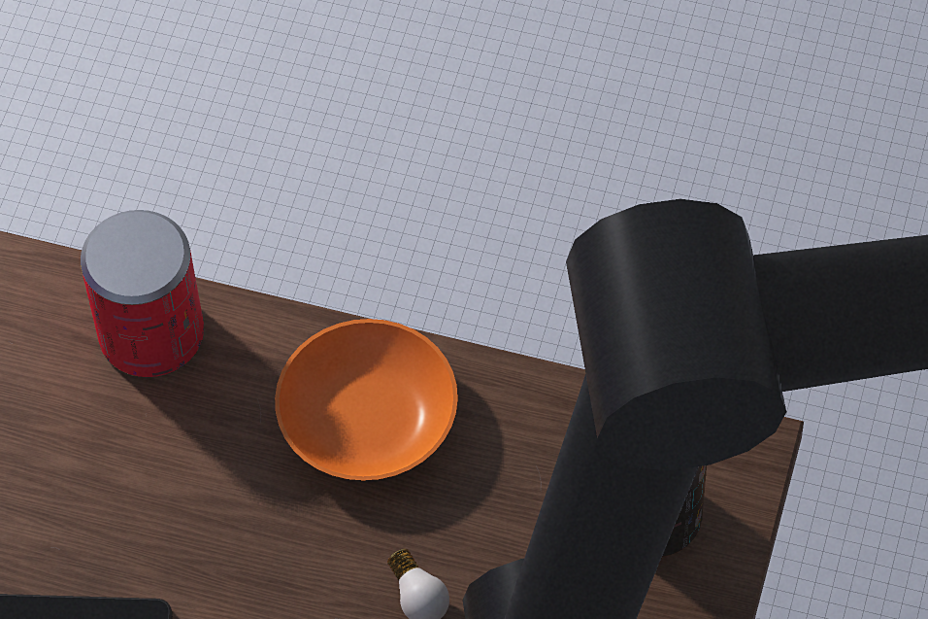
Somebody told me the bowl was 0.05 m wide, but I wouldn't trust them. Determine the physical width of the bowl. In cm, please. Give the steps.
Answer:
Depth ≈ 225.9 cm
Endpoints: (275, 399), (456, 399)
Size in the image = 456 − 275 = 181 px
Focal length ≈ 3300 px
Real size = depth × size in the image / focal length = 225.9 × 181 / 3300 = 12.4 cm
